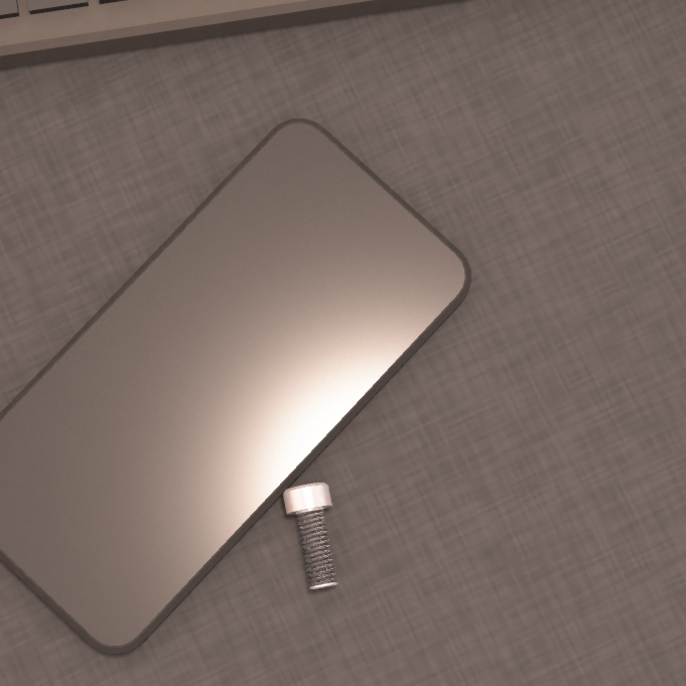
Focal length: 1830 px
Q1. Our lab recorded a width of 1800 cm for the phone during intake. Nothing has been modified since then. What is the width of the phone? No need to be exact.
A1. 1800 cm can't be right. It looks like about 7 cm.

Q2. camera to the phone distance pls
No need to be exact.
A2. 49 cm

